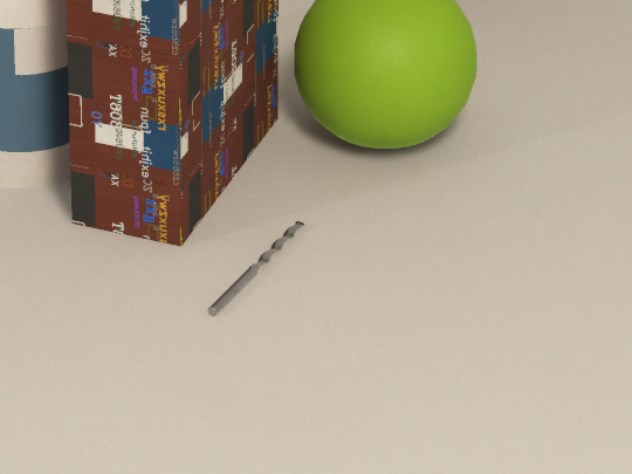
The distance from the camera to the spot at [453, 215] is 4.6ft.
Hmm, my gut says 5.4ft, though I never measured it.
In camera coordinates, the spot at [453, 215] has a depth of 4.6ft.
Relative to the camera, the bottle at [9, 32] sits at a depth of 4.6ft.
